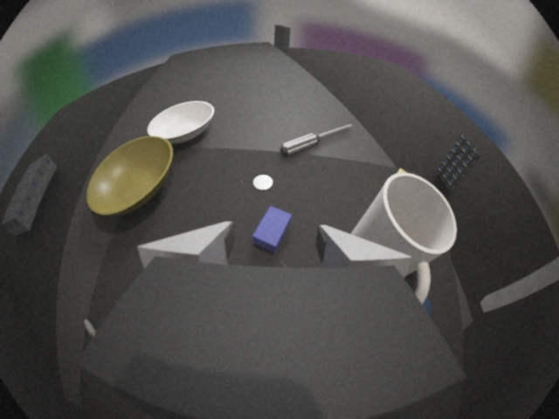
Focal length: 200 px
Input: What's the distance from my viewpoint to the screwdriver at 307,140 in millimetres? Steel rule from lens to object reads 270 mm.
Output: 270
